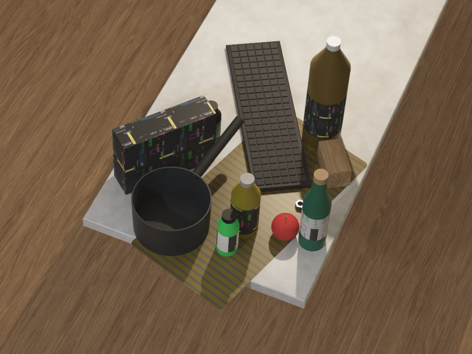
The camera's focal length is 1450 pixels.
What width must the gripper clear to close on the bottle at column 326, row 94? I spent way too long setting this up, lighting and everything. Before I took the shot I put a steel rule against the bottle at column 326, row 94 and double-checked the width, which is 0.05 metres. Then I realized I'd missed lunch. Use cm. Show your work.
Real span = 5.0 cm (as stated)
There's nothing to calculate: the width is 5.0 cm.
